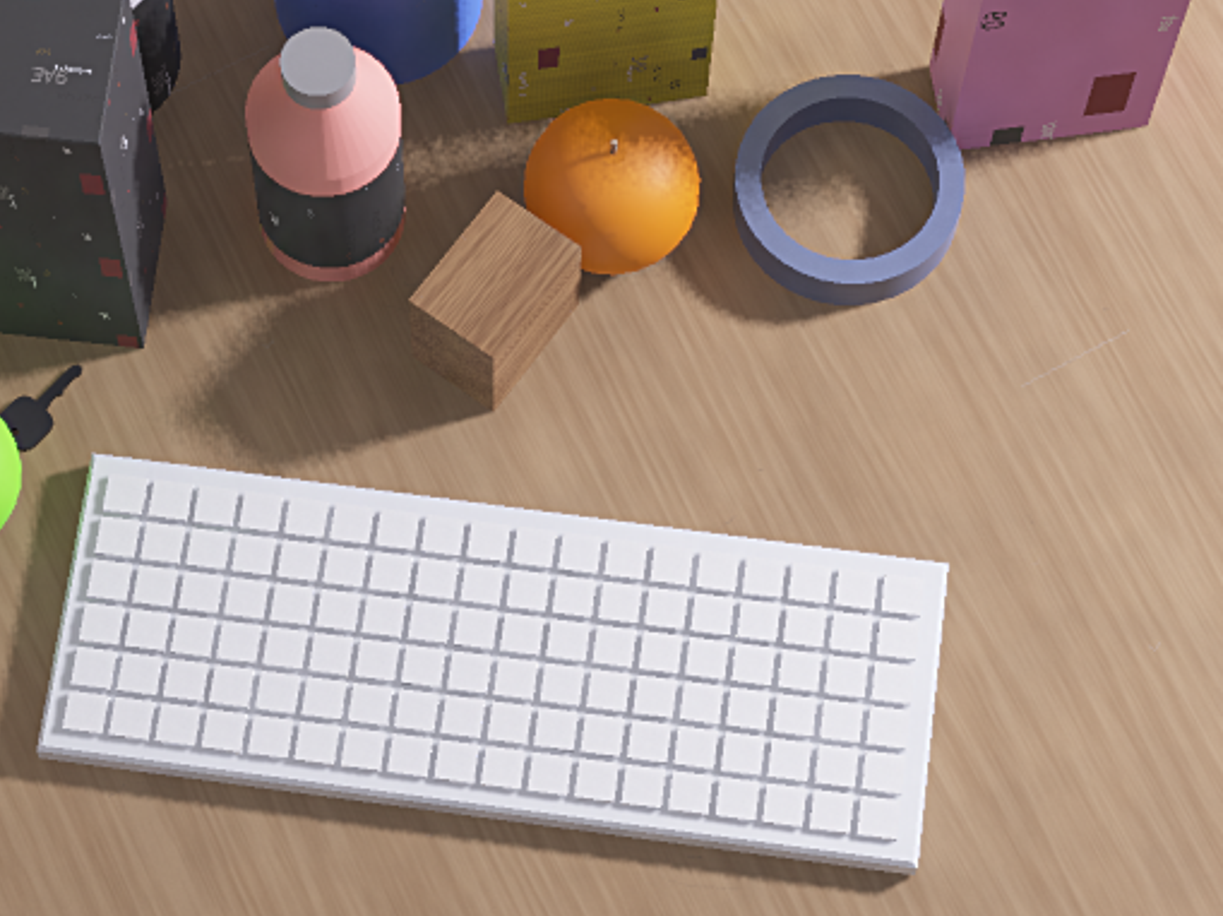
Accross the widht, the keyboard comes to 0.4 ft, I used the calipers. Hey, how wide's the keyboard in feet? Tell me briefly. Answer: Using the given value, 0.4 ft.
